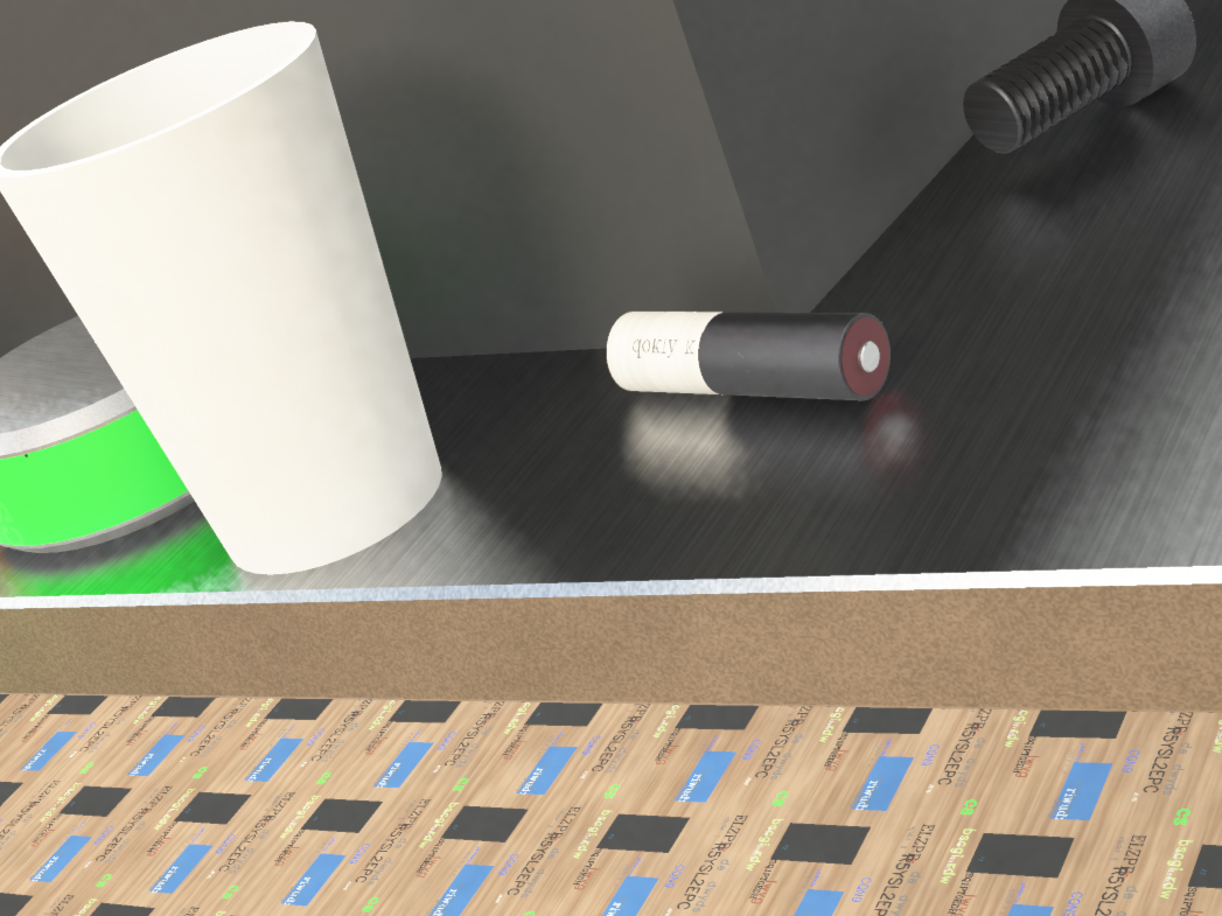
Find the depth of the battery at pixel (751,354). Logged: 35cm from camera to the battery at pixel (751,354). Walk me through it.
Distance from the camera = 35.0 cm (from the question)
Answer: 35.0 cm
